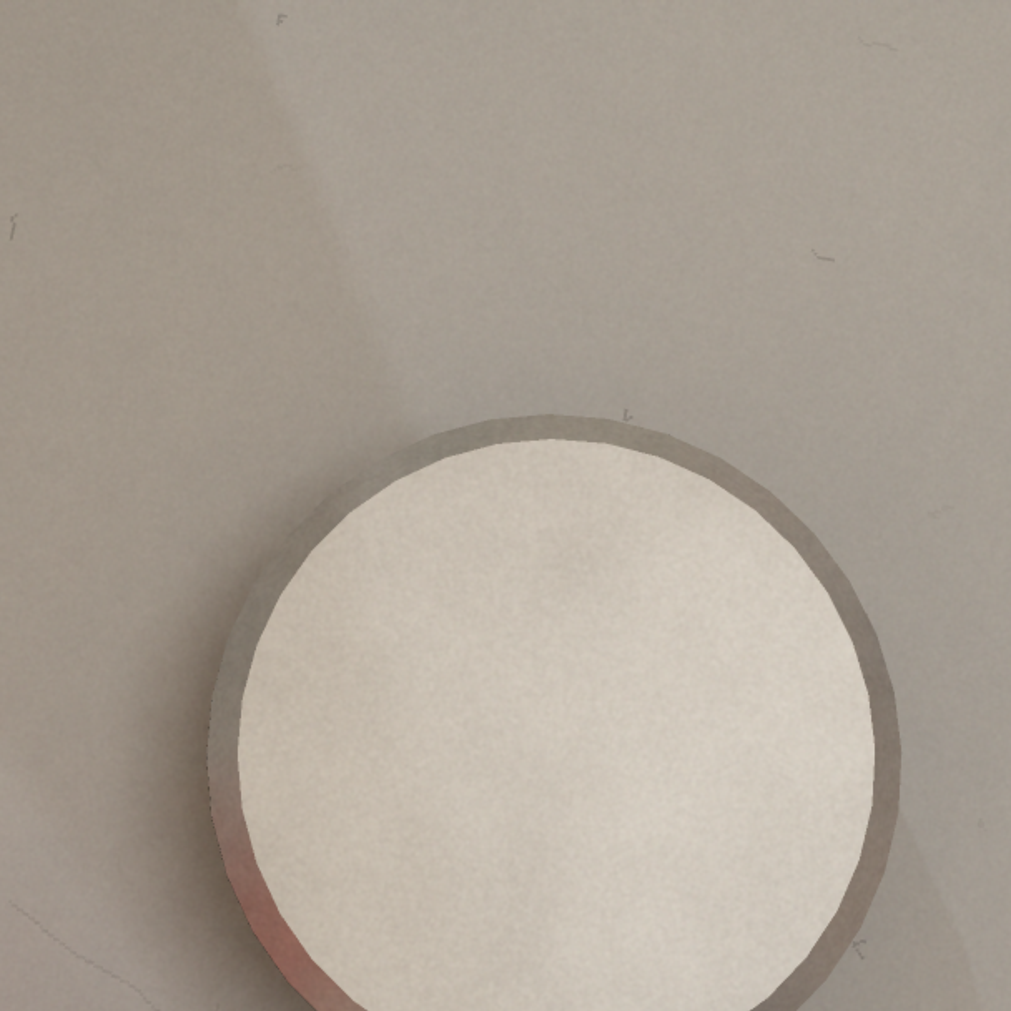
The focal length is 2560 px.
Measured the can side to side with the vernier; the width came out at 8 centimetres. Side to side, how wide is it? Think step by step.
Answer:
Physical size = 8.0 cm (given)
No estimate is needed, so the answer is 8.0 cm.
